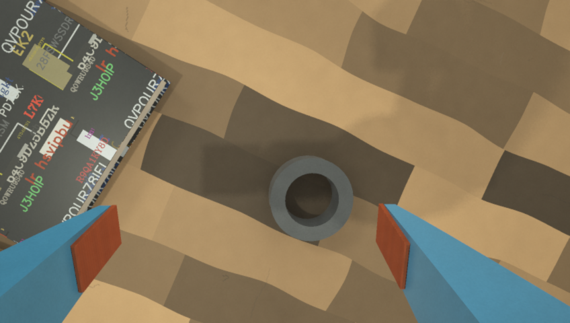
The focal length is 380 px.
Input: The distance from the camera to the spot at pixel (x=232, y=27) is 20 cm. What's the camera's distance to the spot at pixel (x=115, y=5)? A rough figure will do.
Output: Depth: 19 cm.
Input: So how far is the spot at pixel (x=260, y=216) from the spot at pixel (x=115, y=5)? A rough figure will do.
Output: I get 13 cm.
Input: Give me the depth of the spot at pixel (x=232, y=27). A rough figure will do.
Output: Depth: 20 cm.
